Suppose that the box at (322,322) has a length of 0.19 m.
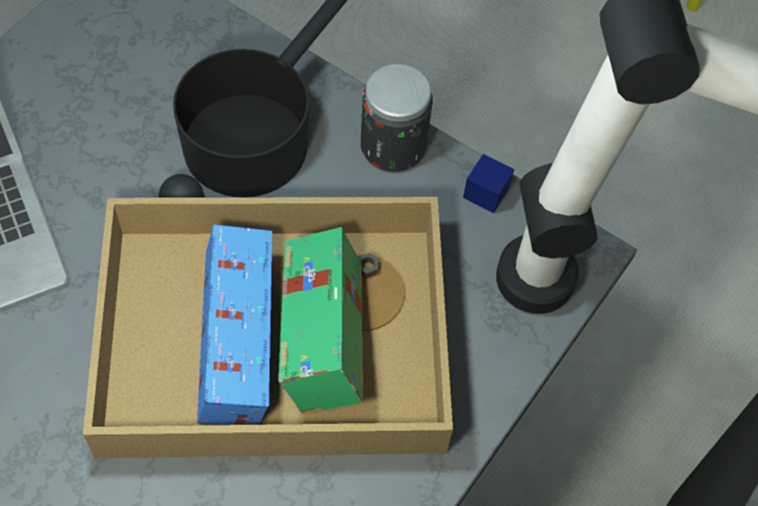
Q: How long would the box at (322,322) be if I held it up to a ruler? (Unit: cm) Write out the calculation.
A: Actual size ≈ 19.0 cm, as given
Answer: 19.0 cm
